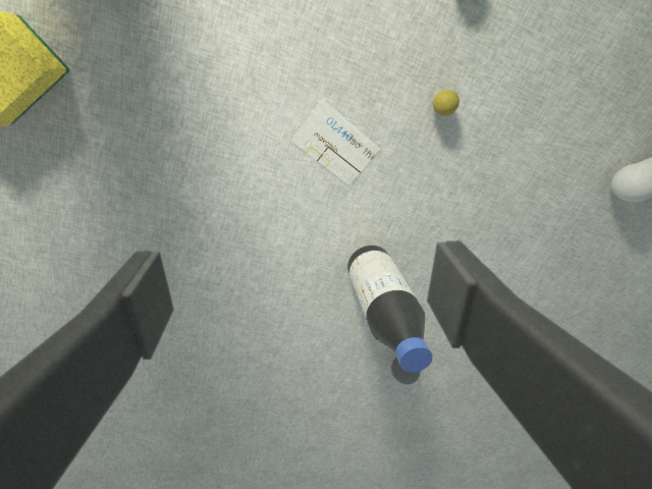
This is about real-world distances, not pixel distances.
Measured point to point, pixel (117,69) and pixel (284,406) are 52 centimeters apart.
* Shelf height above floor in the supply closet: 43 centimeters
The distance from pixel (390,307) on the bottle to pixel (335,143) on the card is 19 centimeters.
